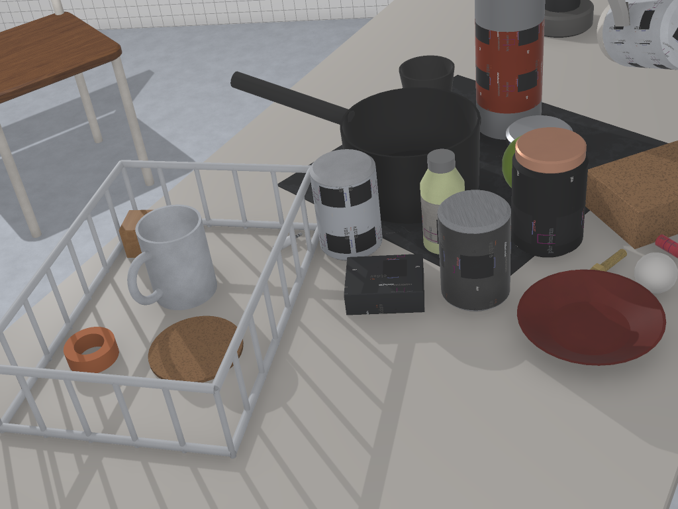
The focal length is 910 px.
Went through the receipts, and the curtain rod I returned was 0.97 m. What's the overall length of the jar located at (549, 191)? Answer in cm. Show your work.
Distance from the camera ≈ 100.0 cm
Edge pixels: (548, 257), (550, 127)
Span in pixels = √((550 − 548)² + (257 − 127)²) = 130 px
Physical span = distance from the camera × span in pixels ÷ focal length = 100.0 × 130 ÷ 910 = 14.3 cm
